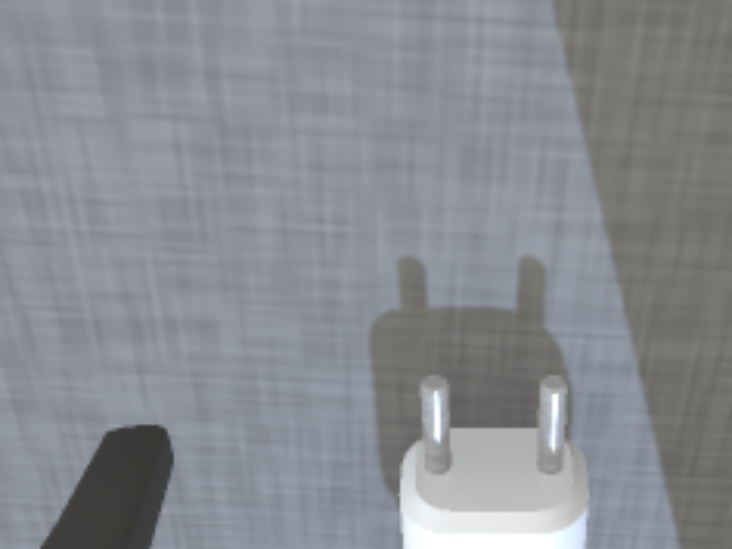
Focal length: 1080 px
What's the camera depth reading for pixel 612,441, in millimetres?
191
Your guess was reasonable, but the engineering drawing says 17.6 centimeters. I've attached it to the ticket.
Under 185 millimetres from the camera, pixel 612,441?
Yes
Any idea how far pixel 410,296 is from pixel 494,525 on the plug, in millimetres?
37
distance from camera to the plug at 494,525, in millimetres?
157
